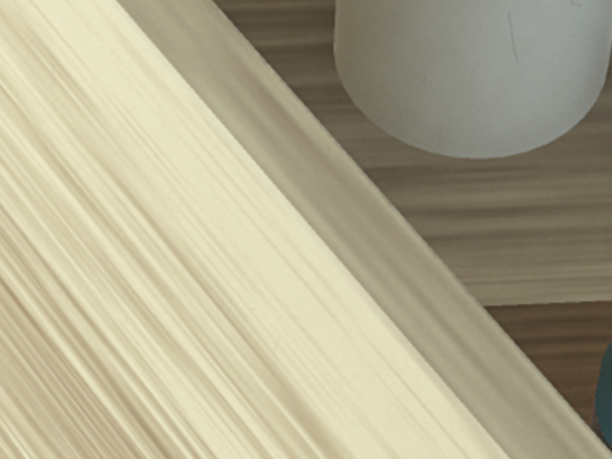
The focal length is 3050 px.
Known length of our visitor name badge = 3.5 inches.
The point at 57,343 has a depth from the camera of 23.6 inches.
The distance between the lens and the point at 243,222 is 18.8 inches.
